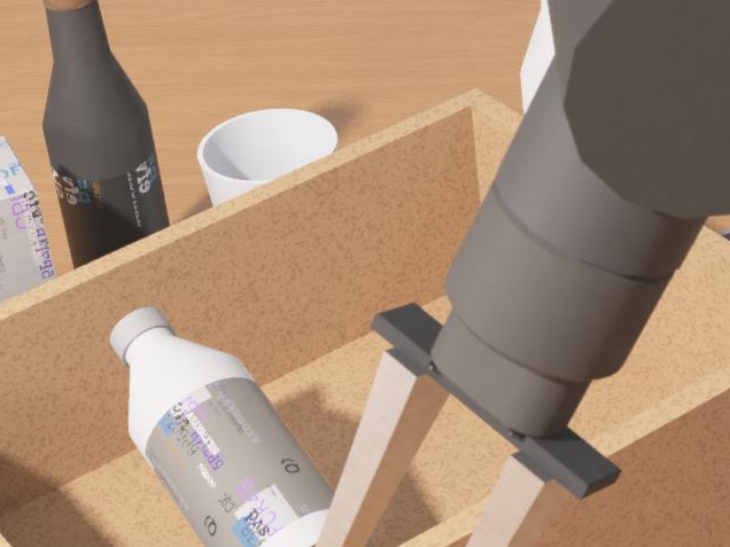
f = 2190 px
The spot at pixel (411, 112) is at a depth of 57.7 inches.
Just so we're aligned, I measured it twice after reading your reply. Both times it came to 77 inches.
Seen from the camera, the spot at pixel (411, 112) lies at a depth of 77 inches.
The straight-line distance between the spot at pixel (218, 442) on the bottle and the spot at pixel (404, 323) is 17.3 inches.
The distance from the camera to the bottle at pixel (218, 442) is 53 inches.
